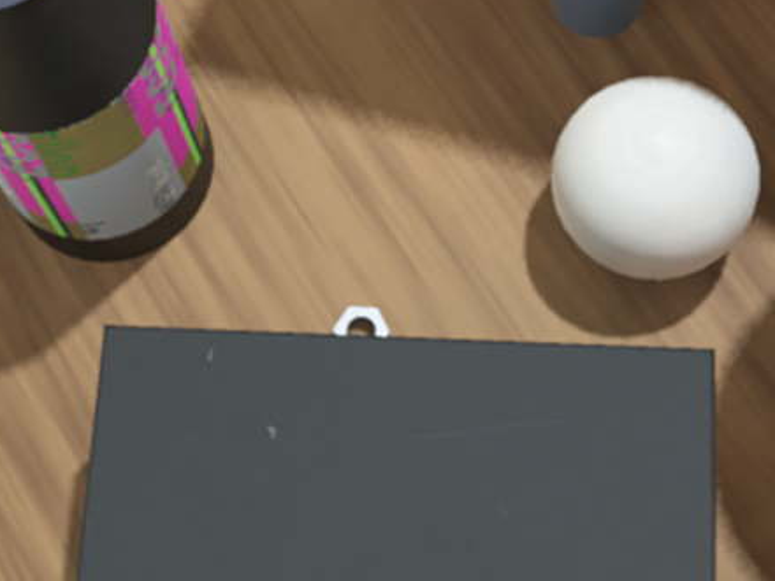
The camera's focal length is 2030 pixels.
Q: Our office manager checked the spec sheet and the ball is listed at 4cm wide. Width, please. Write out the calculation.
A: Actual size = 4.0 cm (your figure)
No estimate is needed, so the answer is 4.0 cm.
